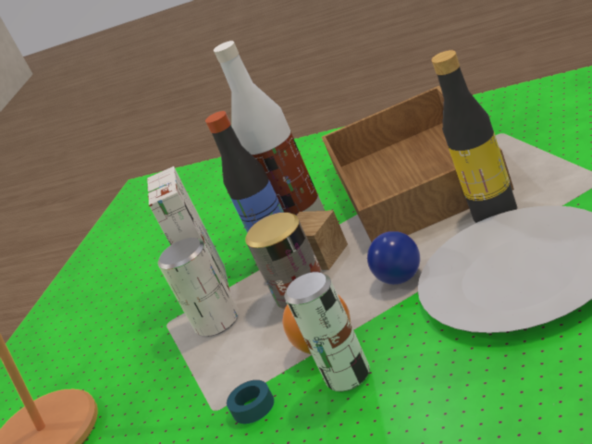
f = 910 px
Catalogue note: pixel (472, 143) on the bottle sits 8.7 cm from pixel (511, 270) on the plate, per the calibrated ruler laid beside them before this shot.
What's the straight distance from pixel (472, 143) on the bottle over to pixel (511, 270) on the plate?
8.7 cm
